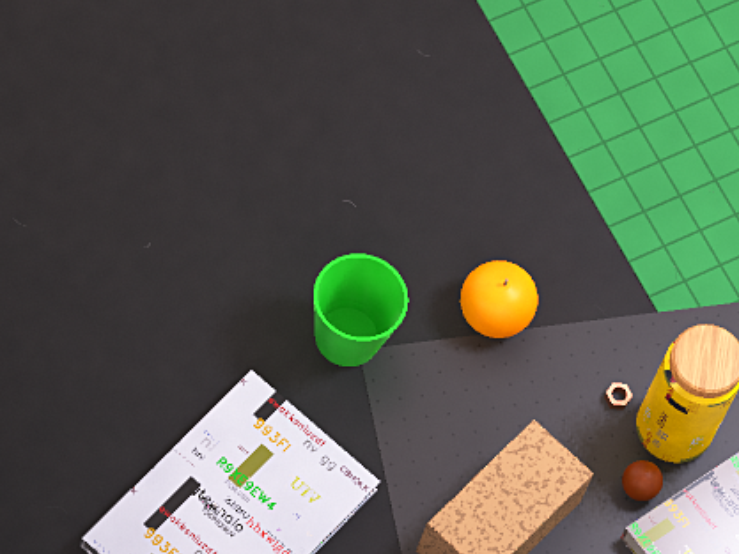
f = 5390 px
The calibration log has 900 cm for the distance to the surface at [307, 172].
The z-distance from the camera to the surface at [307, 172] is 900 cm.
